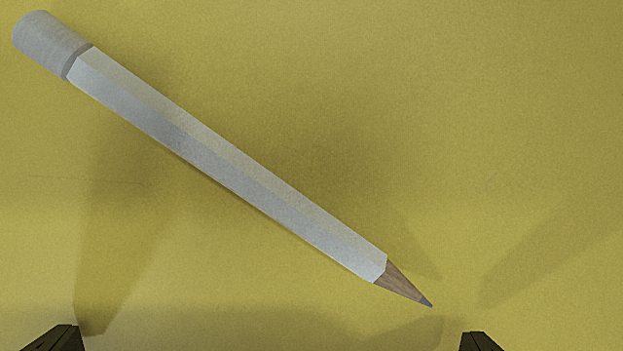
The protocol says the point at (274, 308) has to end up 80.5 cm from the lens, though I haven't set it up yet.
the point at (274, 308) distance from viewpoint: 10.9 cm
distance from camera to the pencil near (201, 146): 8.1 cm
